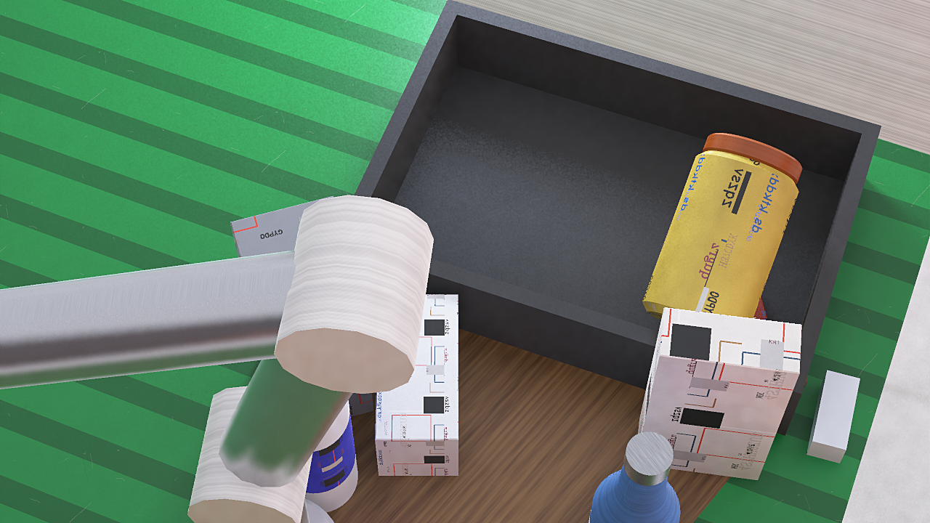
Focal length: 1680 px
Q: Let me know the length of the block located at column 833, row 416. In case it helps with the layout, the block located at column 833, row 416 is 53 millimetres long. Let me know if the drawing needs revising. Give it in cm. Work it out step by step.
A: Physical span = 5.3 cm (given)
Answer: 5.3 cm
